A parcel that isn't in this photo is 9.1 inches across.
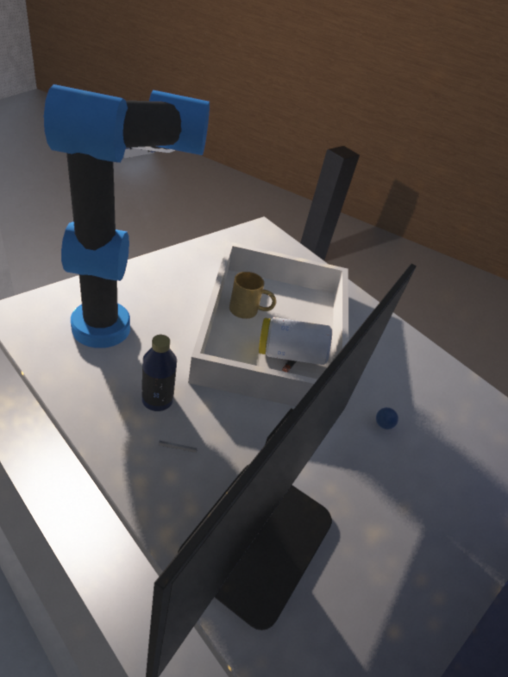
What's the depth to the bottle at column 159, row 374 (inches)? Roughly 32.3 inches.
